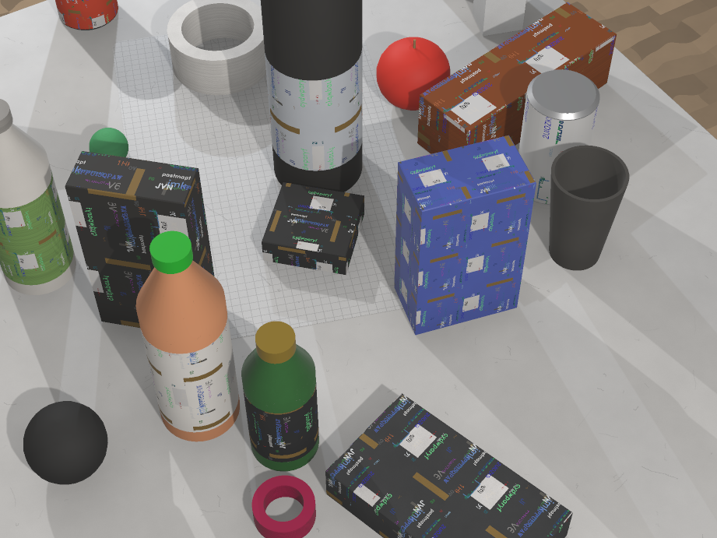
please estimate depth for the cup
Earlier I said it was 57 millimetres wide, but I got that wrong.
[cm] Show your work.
True size ≈ 5.8 cm
Edge pixels: (550, 207), (617, 209)
Size in pixels = √((617 - 550)² + (209 - 207)²) = 67 px
Focal length ≈ 1260 px
Distance = focal length · true size / size in pixels = 1260 · 5.8 / 67 = 109.1 cm
